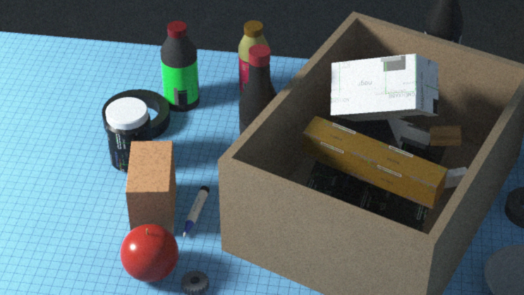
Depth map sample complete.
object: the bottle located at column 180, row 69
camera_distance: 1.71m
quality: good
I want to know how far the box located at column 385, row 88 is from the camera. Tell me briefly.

The distance between the lens and the box located at column 385, row 88 is 1.46m.

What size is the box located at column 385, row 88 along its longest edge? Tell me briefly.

Along its longest axis, the box located at column 385, row 88 measures 0.16m.

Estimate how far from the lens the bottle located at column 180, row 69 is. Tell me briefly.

The camera sees the bottle located at column 180, row 69 at a depth of 1.71m.

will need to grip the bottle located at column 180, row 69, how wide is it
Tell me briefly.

The bottle located at column 180, row 69 has a width of 0.06m.

